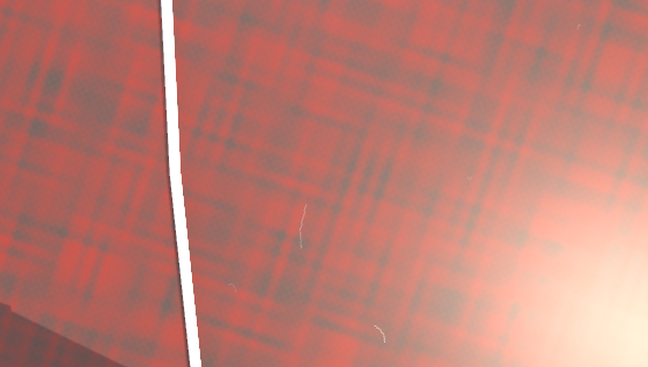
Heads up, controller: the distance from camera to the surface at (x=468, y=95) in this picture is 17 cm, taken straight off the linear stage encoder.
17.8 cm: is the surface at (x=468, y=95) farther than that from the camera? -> no
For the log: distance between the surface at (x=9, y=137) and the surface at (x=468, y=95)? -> 11.7 cm
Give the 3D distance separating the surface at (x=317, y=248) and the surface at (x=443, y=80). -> 5.3 cm
